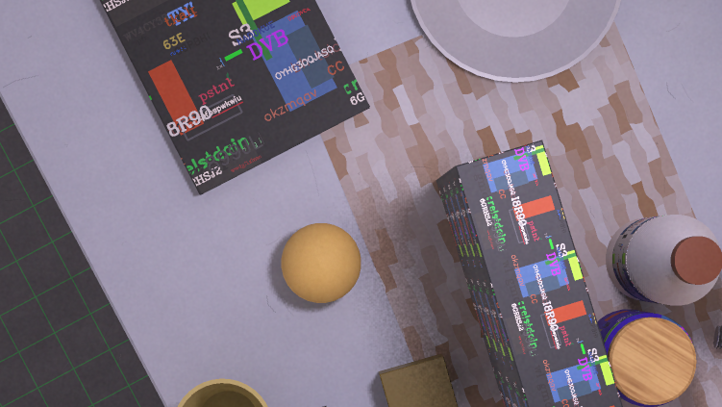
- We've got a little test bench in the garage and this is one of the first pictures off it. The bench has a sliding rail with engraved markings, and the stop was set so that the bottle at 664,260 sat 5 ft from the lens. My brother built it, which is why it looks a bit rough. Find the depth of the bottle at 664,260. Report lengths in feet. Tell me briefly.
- The depth is 5 ft.
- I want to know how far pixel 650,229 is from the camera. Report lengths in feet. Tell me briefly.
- 5 ft.
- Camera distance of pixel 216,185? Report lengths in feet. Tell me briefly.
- Depth: 6 ft.
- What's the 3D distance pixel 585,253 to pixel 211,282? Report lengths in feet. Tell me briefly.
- 1 ft
